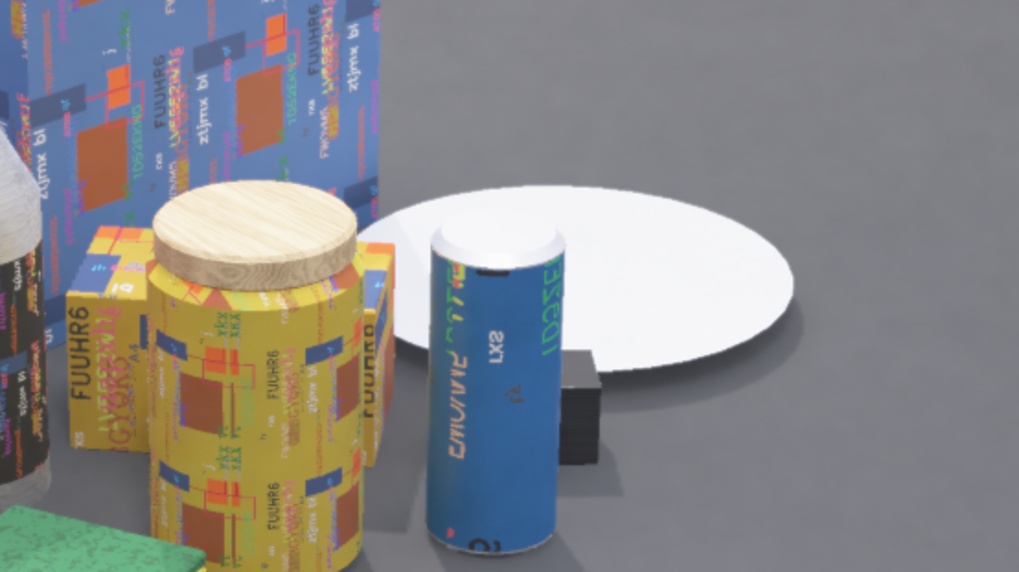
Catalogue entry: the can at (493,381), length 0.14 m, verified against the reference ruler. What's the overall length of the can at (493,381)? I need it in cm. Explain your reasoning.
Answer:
Actual span = 14.0 cm (given)
There's nothing to calculate: the length is 14.0 cm.
